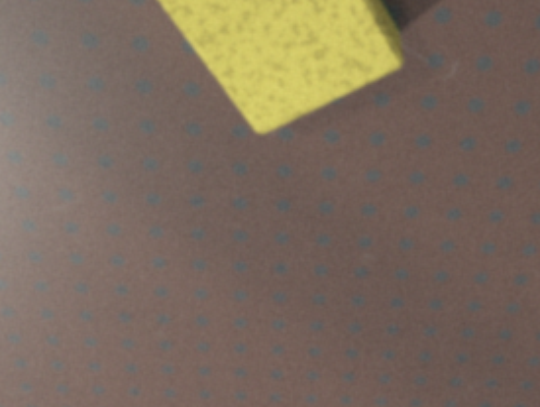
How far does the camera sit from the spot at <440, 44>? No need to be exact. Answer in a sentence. The z-distance from the camera to the spot at <440, 44> is 42 cm.
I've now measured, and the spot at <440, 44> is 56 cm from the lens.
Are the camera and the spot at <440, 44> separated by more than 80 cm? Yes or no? No
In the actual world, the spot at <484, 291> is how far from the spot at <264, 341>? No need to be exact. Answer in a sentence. The Euclidean distance from the spot at <484, 291> to the spot at <264, 341> measures 18 cm.
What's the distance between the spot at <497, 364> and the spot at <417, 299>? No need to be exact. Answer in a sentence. The distance from the spot at <497, 364> to the spot at <417, 299> is 10 cm.
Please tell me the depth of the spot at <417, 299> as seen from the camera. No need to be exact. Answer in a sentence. The camera sees the spot at <417, 299> at a depth of 69 cm.
